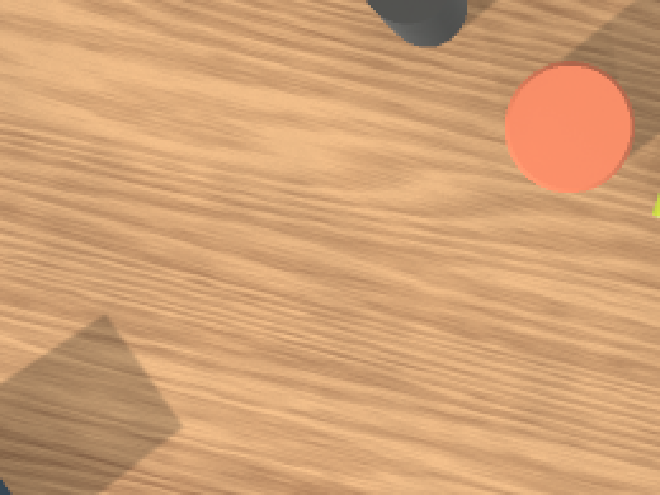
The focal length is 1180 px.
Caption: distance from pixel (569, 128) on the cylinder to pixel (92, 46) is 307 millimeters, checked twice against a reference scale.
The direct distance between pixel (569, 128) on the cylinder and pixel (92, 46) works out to 307 millimeters.
